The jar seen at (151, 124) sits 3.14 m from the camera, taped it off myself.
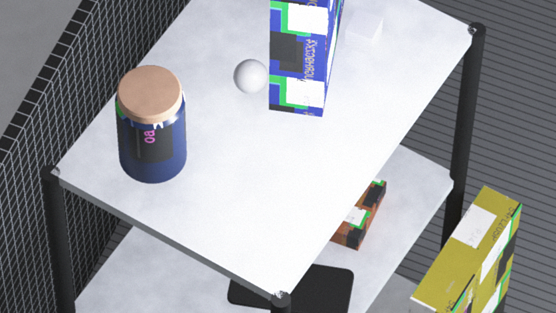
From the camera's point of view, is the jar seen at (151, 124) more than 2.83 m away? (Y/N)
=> Y
